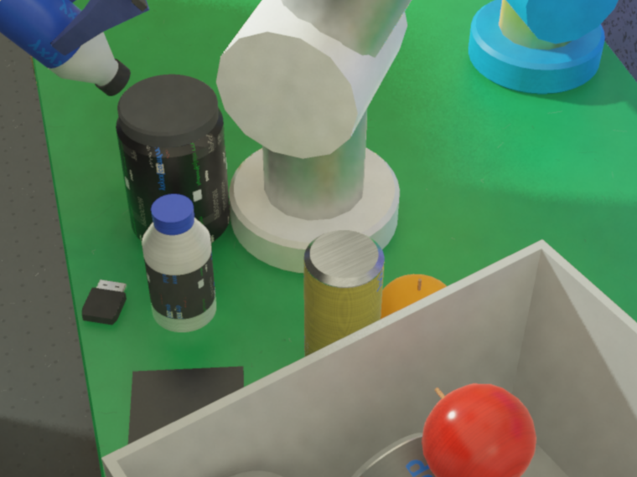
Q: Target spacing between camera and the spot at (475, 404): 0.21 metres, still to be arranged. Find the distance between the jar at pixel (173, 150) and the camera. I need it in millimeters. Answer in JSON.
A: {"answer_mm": 857}
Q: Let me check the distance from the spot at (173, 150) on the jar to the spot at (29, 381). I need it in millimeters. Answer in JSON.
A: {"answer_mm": 1207}
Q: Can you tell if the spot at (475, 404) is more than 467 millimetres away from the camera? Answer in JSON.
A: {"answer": true}
